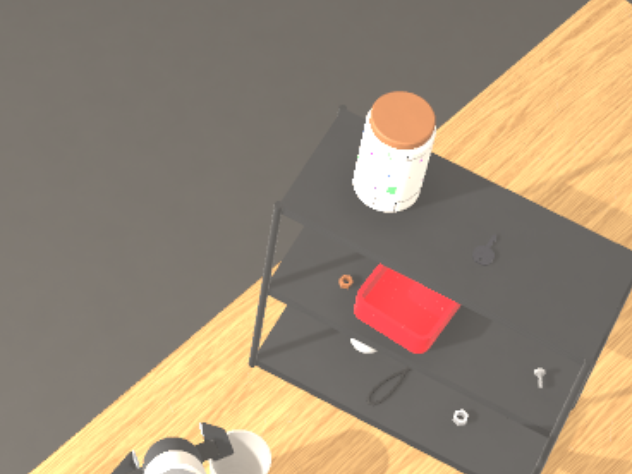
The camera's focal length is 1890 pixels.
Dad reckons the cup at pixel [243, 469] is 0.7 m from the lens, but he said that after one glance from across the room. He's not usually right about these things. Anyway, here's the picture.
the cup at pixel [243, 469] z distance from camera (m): 2.6
